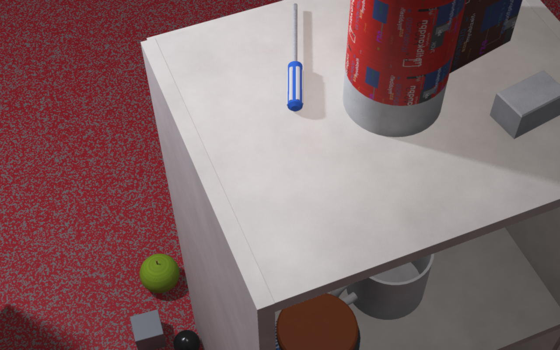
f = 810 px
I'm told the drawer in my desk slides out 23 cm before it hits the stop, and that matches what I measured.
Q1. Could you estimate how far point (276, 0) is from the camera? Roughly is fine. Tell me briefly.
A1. 170 cm or so.

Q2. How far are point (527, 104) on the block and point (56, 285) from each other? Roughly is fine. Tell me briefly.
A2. About 86 cm, straight-line.

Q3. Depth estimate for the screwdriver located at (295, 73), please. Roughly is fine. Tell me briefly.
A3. 72 cm or so.

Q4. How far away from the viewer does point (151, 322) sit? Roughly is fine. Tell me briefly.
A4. 120 cm or so.

